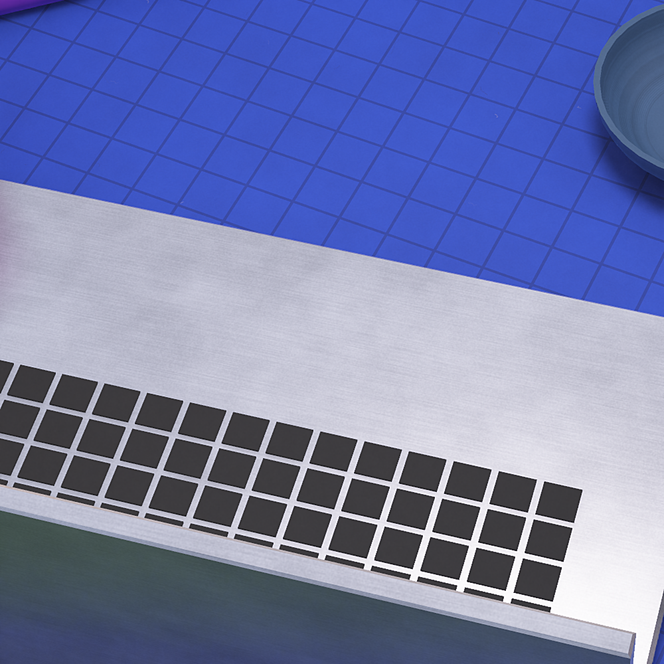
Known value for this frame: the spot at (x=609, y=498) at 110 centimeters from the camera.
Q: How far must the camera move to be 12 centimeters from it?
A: 98 centimeters
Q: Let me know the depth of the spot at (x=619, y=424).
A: 112.5 centimeters
